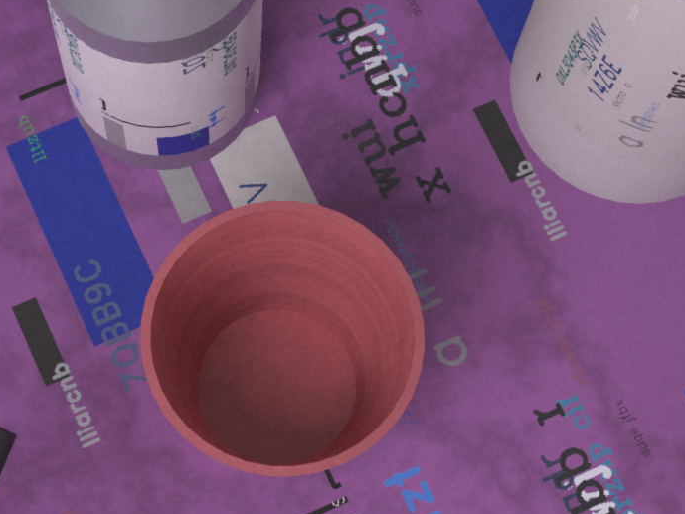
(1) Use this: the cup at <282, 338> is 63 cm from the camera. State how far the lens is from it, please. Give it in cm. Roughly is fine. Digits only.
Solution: 63
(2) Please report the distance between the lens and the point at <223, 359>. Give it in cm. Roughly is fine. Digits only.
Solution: 63
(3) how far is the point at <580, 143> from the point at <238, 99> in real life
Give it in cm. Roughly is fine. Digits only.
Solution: 12
